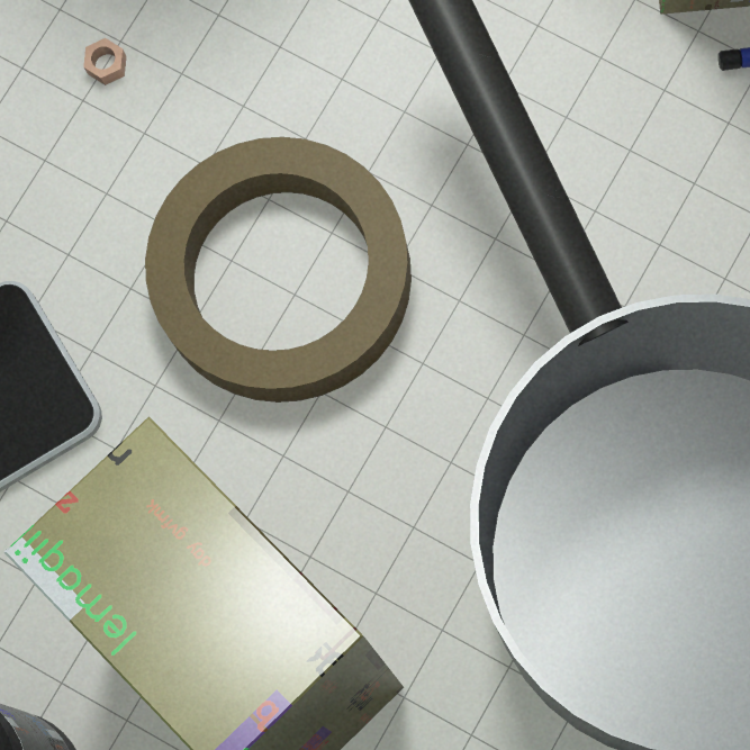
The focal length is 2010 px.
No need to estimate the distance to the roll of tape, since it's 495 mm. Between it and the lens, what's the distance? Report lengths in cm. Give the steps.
Depth ≈ 49.5 cm (given)
So the depth is 49.5 cm.
